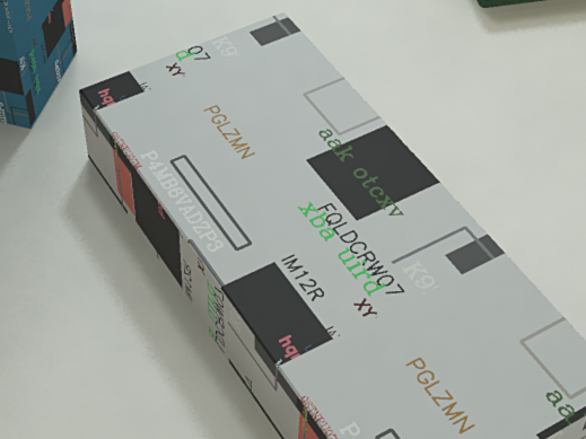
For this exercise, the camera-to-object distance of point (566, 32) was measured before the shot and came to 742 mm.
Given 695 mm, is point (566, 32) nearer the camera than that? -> No.
